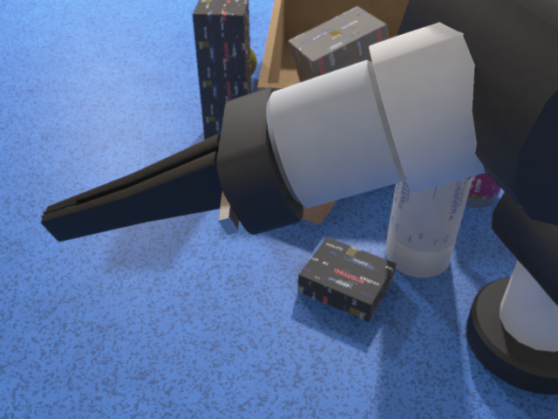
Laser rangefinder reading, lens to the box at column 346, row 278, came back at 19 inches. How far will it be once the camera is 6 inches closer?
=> That comes to 13 inches.
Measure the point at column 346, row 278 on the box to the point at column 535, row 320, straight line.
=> 5.7 inches
